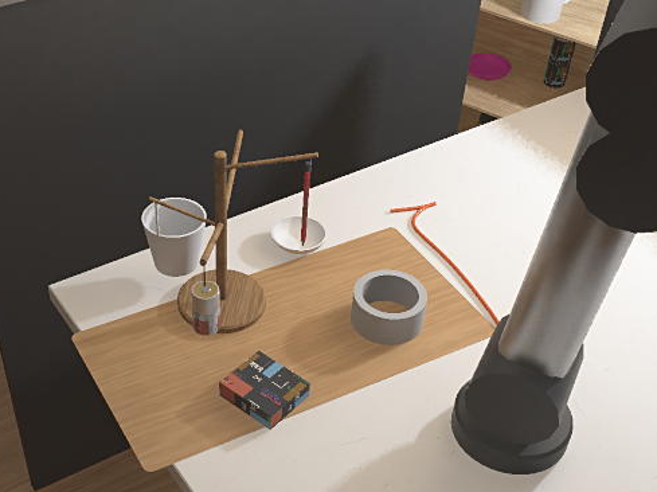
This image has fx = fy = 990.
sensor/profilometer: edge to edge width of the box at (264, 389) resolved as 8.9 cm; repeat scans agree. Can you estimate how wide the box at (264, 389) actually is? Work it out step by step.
Actual span: about 8.9 cm (given)
No estimate is needed, so the answer is 8.9 cm.
